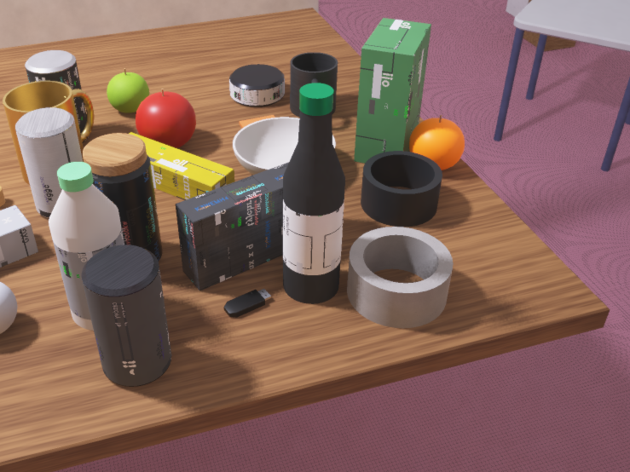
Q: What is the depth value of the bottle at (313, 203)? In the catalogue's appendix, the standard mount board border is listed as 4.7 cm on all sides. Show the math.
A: Actual size ≈ 5.7 cm
Edges: (283, 193), (343, 193)
Size in pixels = 343 − 283 = 60 px
Focal length ≈ 720 px
Depth = focal length × actual size ÷ size in pixels = 720 × 5.7 ÷ 60 = 68.4 cm
